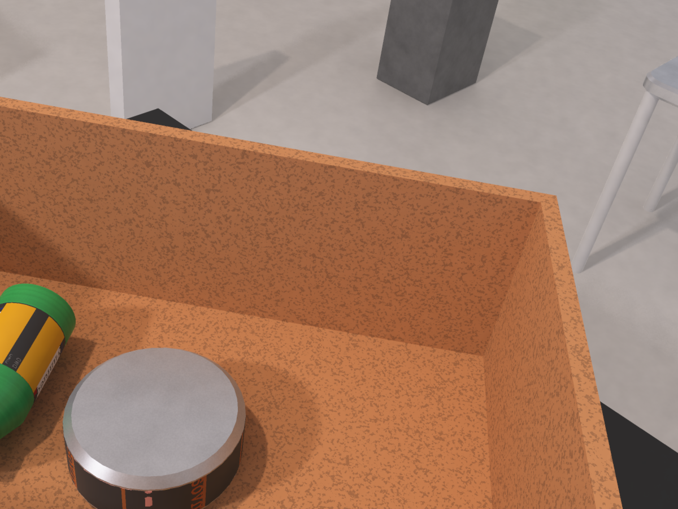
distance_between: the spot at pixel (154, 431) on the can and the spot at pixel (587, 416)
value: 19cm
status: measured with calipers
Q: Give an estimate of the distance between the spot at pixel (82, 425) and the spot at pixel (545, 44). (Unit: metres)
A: 2.576 metres.
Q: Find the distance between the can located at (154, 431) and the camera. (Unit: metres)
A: 0.35 metres.
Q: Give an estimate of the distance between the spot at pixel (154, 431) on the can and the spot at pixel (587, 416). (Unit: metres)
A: 0.19 metres.
